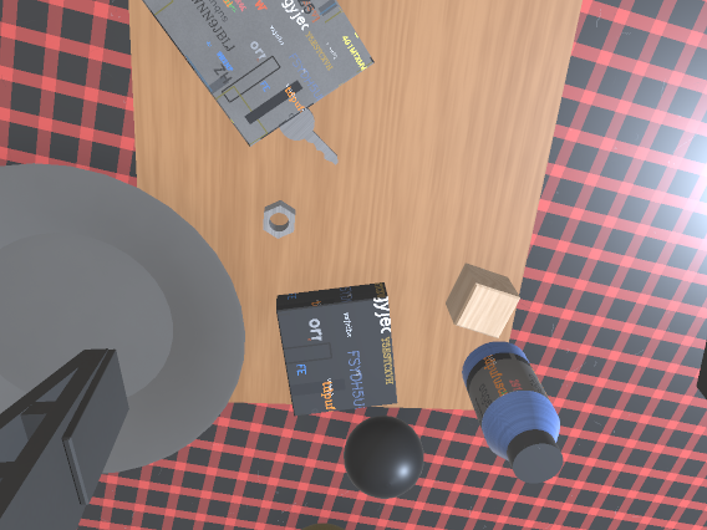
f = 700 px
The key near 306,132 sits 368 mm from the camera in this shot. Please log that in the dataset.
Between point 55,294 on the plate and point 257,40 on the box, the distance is 213 mm.
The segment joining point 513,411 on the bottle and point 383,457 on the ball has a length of 84 mm.
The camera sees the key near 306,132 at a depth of 368 mm.
